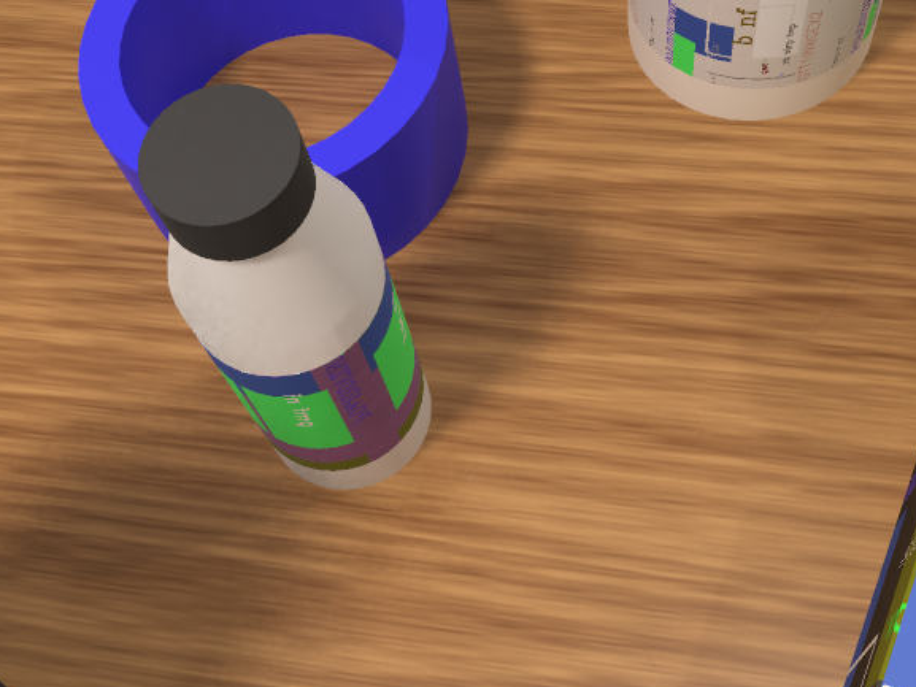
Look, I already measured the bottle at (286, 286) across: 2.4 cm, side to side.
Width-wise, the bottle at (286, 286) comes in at 2.4 cm.
